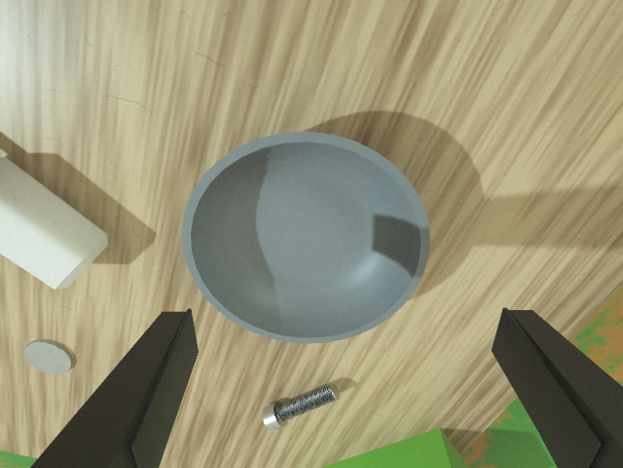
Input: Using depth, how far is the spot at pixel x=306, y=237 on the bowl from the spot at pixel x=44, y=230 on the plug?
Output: 9.1 centimetres
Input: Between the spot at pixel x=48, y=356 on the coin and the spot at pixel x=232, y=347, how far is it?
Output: 9 centimetres
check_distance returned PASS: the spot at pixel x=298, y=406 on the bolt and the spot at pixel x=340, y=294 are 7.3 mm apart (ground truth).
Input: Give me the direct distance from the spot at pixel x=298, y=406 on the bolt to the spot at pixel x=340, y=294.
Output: About 7.3 centimetres, going by the photo. Is 7.3 mm a typo?
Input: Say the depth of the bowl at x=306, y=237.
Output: 15 centimetres
